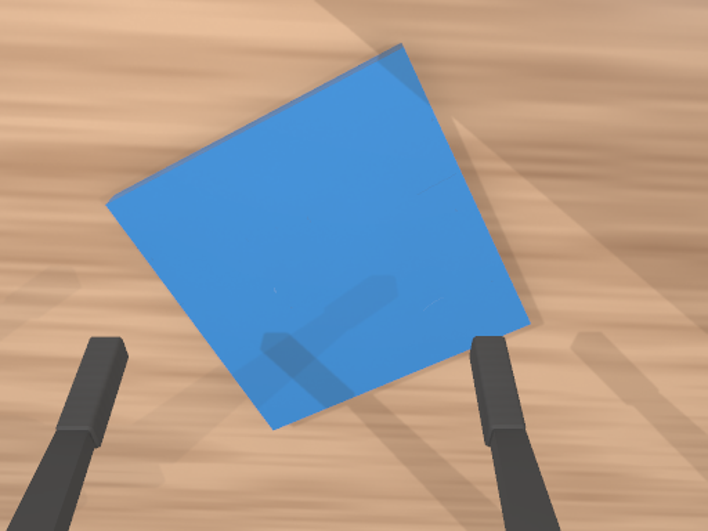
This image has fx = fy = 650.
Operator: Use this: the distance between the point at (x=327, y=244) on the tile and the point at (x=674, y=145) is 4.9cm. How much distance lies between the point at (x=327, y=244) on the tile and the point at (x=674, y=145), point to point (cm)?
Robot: 4.9 cm
